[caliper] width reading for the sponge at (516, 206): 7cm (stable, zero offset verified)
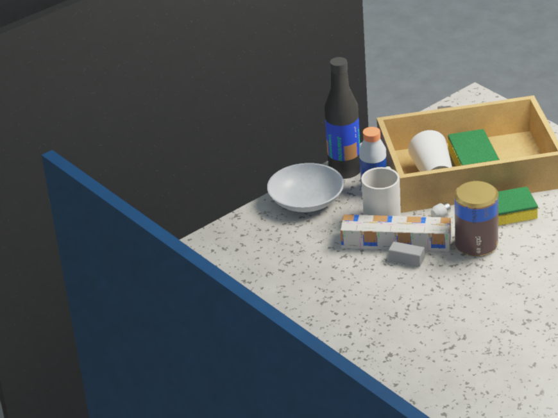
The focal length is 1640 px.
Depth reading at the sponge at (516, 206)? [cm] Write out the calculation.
Real size ≈ 7.0 cm (given)
Opposite edges: (498, 208), (535, 201)
Apparent size = √((535 - 498)² + (208 - 201)²) = 38 px
Distance from the camera = focal length · real size / apparent size = 1640 · 7.0 / 38 = 302.1 cm
